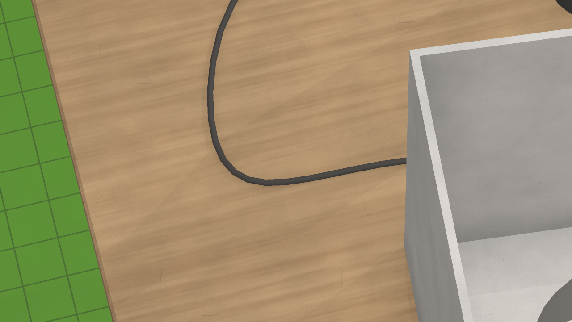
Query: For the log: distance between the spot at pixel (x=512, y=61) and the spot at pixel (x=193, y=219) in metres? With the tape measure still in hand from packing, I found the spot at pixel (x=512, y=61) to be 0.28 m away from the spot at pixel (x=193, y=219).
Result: 0.28 m
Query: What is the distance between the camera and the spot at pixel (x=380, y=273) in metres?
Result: Roughly 1.56 m
